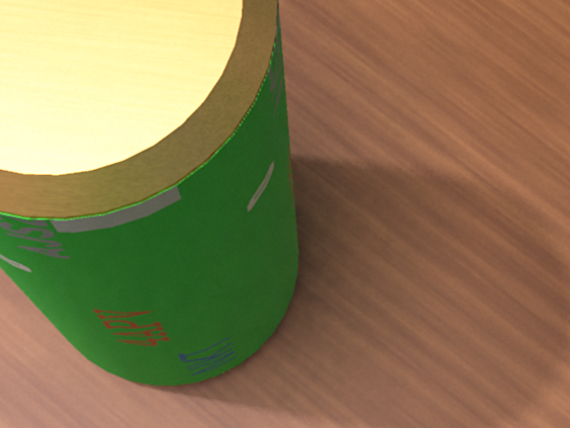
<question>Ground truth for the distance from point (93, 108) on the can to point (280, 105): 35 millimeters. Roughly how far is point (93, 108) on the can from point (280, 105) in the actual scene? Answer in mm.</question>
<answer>35 millimeters</answer>
